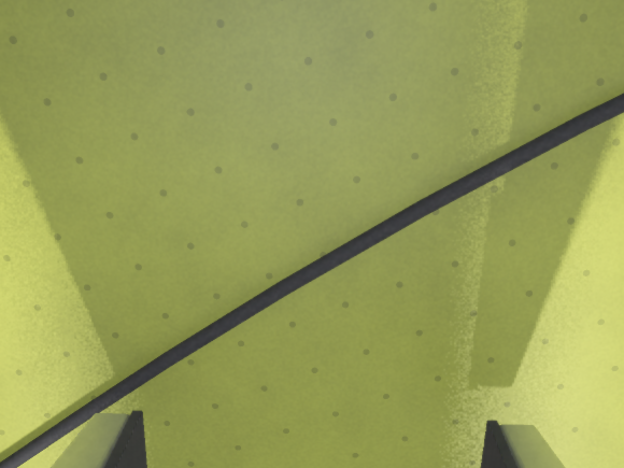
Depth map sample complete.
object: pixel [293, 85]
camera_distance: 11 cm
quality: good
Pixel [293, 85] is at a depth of 11 cm.
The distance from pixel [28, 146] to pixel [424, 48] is 7 cm.
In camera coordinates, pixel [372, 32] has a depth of 11 cm.
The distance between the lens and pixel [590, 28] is 11 cm.
